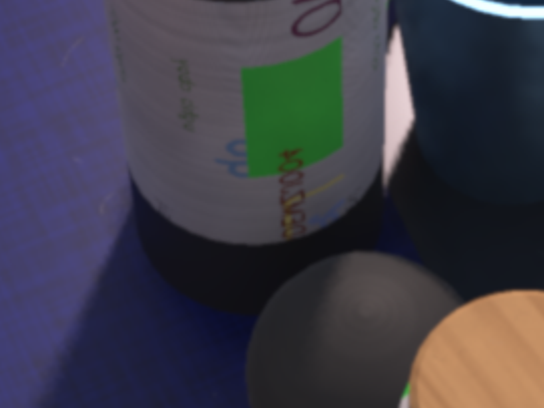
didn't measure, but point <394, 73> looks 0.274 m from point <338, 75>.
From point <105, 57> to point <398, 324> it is 0.178 m.
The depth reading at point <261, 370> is 0.654 m.
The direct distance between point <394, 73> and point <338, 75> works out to 0.135 m.
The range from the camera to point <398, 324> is 0.642 m.
